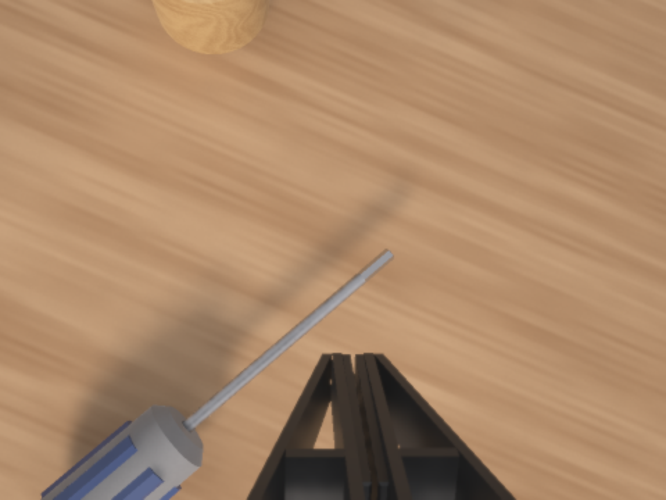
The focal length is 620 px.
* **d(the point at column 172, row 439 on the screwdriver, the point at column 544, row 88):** 14 cm.
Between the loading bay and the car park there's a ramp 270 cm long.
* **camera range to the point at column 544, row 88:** 18.3 cm.
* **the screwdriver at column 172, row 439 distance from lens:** 14.3 cm.
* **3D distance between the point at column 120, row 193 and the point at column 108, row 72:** 3.5 cm.
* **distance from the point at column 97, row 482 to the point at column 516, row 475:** 10.8 cm.
